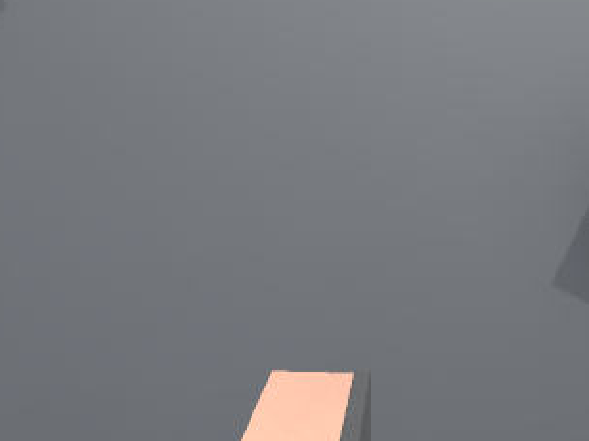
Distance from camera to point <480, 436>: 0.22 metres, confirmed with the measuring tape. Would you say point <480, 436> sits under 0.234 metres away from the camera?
yes
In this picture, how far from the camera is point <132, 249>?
0.211 metres
